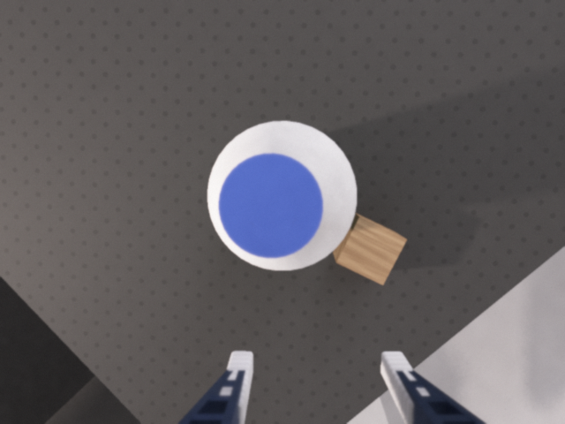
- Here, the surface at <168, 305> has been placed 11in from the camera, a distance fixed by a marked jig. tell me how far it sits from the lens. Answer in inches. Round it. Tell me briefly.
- Based on your figure, 11in.
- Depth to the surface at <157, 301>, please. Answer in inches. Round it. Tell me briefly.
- Depth: 11in.
